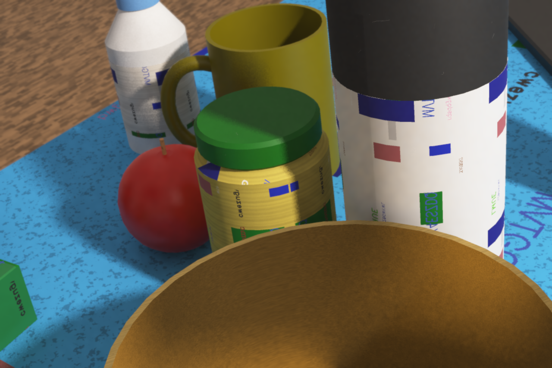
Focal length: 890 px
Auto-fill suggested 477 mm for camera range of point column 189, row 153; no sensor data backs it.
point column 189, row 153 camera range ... 530 mm
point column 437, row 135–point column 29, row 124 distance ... 2023 mm
